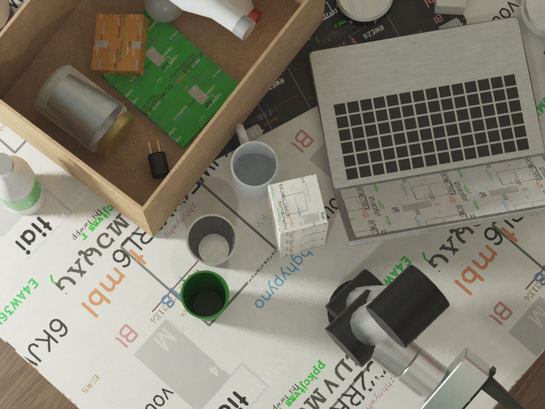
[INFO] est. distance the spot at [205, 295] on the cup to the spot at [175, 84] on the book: 0.3 metres
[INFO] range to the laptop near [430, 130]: 2.78 metres
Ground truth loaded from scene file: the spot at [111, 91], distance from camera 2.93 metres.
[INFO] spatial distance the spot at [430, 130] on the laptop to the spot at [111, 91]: 0.48 metres
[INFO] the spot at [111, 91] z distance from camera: 2.93 metres
